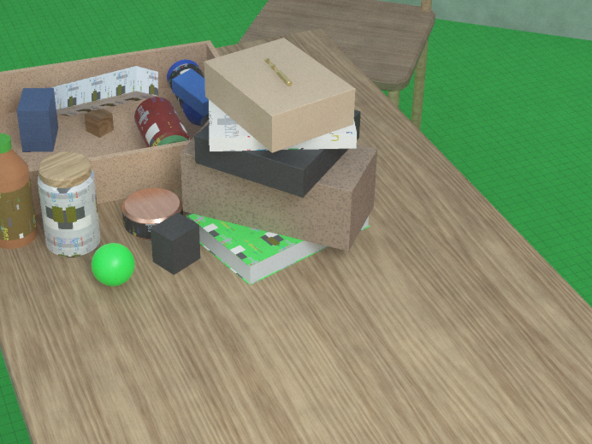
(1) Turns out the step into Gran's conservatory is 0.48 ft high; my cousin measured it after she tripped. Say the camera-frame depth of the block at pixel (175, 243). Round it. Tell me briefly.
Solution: Somewhere near 5 ft.
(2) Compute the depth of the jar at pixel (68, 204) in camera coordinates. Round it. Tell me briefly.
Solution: Somewhere near 5 ft.
